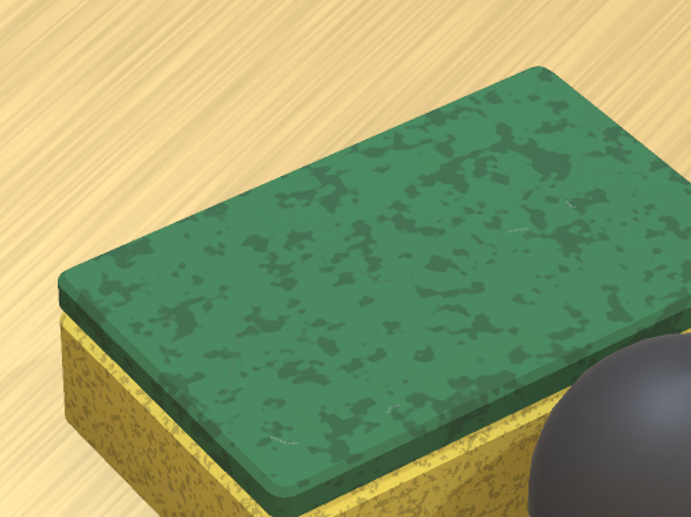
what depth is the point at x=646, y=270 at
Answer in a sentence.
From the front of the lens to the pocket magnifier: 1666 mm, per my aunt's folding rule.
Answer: I'd say 542 mm.
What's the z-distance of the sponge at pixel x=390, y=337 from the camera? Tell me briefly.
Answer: Looks like 531 mm.
